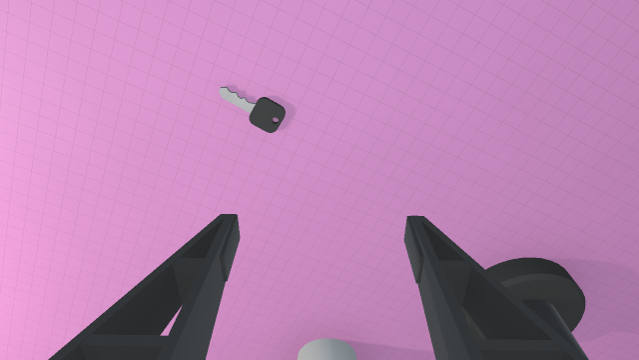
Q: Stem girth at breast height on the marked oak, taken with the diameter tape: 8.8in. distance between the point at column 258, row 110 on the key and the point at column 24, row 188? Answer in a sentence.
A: Measured point to point, the point at column 258, row 110 on the key and the point at column 24, row 188 are 6.6in apart.
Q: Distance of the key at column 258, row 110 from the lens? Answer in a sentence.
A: Seen from the camera, the key at column 258, row 110 lies at a depth of 9.2in.
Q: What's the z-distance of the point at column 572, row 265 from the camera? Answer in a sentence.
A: Seen from the camera, the point at column 572, row 265 lies at a depth of 11.9in.
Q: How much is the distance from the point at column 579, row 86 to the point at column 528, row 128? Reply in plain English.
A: Straight-line distance, the point at column 579, row 86 to the point at column 528, row 128: 1.4in.
